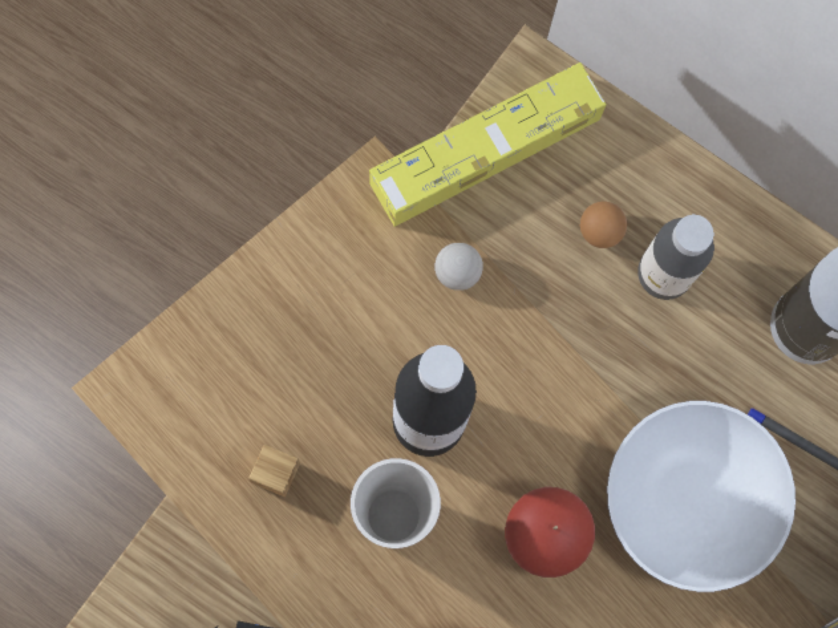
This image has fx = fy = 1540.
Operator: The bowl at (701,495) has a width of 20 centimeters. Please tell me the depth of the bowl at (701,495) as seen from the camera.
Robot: 169 centimeters
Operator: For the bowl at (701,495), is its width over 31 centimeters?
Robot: no
